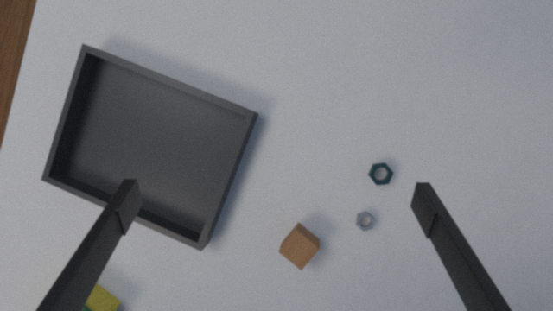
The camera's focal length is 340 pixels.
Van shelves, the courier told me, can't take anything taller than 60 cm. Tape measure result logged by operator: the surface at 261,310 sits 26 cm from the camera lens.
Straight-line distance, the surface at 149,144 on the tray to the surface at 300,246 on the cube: 13 cm.
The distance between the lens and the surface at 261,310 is 26 cm.
